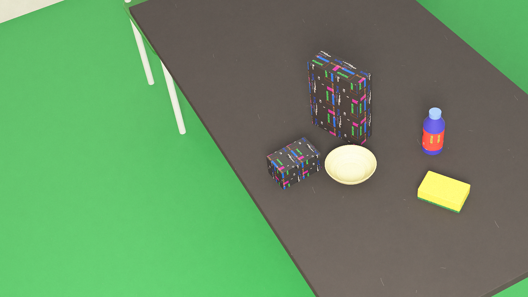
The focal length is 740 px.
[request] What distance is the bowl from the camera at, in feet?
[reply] 6.3
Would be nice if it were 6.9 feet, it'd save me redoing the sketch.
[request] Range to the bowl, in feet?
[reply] 6.3
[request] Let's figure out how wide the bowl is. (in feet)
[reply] 0.4
